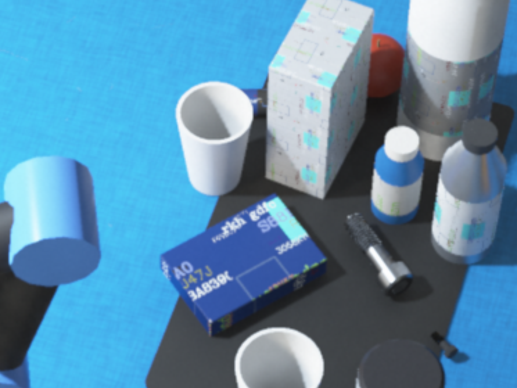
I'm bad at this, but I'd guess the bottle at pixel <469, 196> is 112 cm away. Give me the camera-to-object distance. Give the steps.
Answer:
True size ≈ 5.7 cm
Edge pixels: (438, 186), (501, 196)
Apparent size = √((501 − 438)² + (196 − 186)²) = 64 px
Focal length ≈ 2120 px
Depth = focal length × true size / apparent size = 2120 × 5.7 / 64 = 188.8 cm
